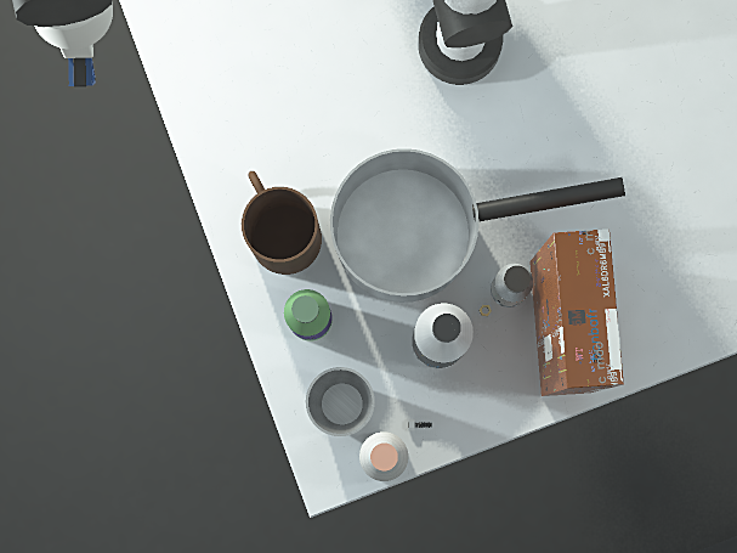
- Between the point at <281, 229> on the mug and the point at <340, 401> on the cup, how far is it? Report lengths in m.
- 0.22 m
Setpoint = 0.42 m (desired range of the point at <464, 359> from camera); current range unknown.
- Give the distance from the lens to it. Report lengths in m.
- 1.62 m
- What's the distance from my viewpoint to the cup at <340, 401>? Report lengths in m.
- 1.61 m
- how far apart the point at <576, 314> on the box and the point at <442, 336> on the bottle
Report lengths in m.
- 0.14 m
